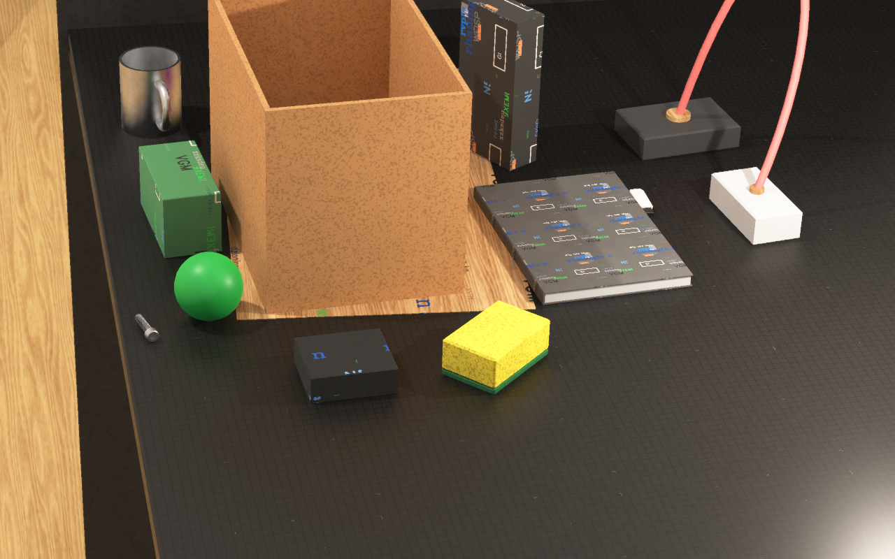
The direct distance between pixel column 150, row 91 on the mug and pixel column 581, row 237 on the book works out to 0.52m.
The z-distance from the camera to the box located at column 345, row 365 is 2.19m.
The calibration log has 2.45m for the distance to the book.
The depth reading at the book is 2.45m.
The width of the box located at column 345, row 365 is 0.09m.
